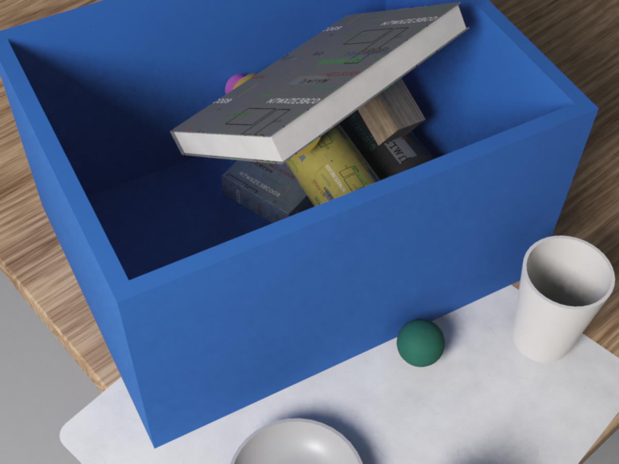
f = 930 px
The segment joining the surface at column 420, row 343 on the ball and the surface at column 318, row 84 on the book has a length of 24.1 cm.
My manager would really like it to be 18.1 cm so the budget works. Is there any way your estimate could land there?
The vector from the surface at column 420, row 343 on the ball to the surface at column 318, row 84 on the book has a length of 24.1 cm.
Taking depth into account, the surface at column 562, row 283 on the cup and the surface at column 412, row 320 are 14 cm apart.
